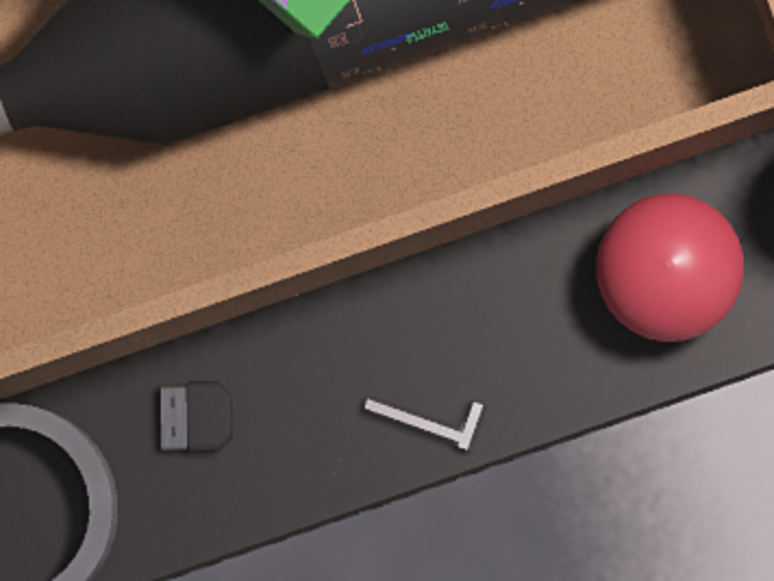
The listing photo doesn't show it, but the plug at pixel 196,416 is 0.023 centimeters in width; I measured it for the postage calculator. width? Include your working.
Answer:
0.023 centimeters can't be right, so I'll go by the picture.
Depth ≈ 241.7 cm
Edge pixels: (161, 416), (231, 416)
Size in the image = 231 - 161 = 70 px
Focal length ≈ 5330 px
Physical size = depth * size in the image / focal length = 241.7 * 70 / 5330 = 3.2 cm
